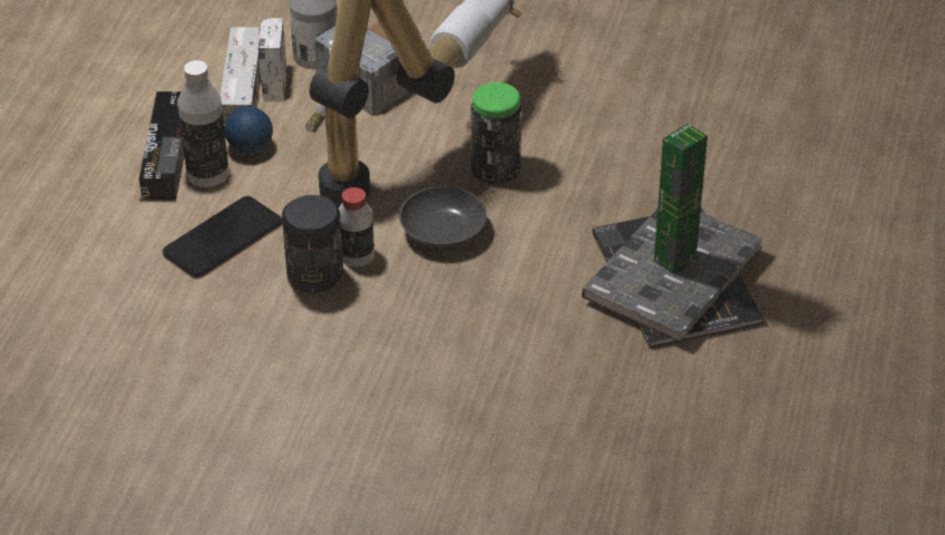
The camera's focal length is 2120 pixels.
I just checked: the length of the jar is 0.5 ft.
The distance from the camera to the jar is 10.2 ft.
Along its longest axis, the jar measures 0.5 ft.
